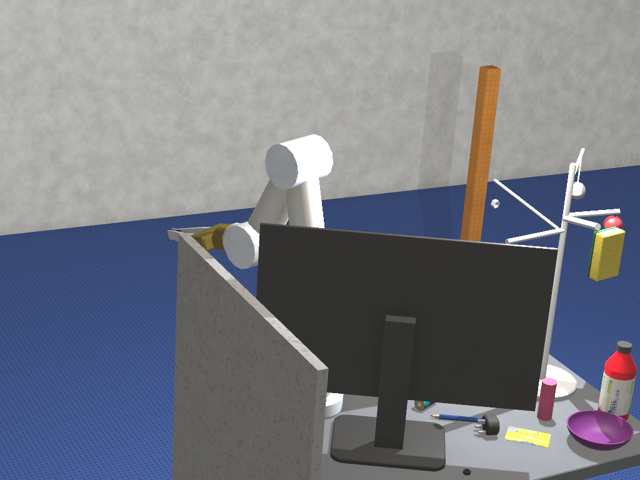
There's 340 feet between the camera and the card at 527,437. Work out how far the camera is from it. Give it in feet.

I think there's been a mix-up: it looks like 9.1 feet, not 340 feet.

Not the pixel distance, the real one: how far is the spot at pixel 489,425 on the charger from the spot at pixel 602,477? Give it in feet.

4.5 feet.

